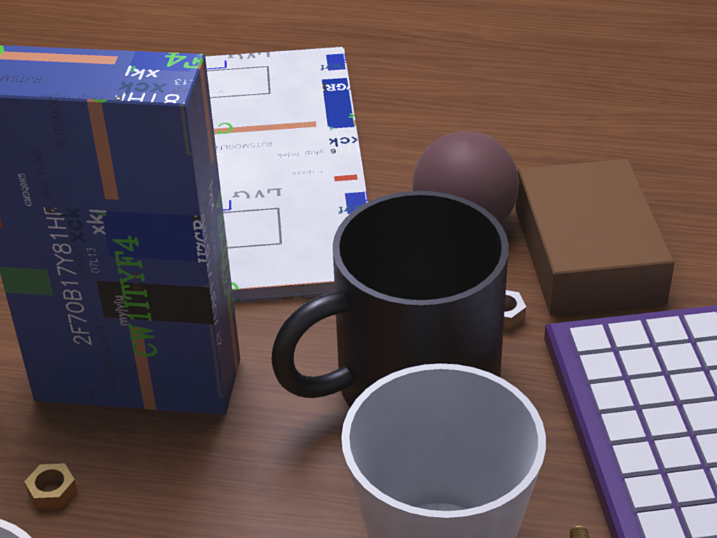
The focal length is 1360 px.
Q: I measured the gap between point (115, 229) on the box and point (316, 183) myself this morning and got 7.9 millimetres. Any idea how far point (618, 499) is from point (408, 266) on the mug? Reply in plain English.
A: Somewhere around 154 millimetres.
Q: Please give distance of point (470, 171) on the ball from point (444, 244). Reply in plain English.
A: 65 millimetres
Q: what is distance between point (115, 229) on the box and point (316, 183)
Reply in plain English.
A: That 7.9 millimetres doesn't fit this picture. I'd estimate 206 millimetres.
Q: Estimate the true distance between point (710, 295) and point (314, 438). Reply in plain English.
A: Straight line: 222 millimetres.
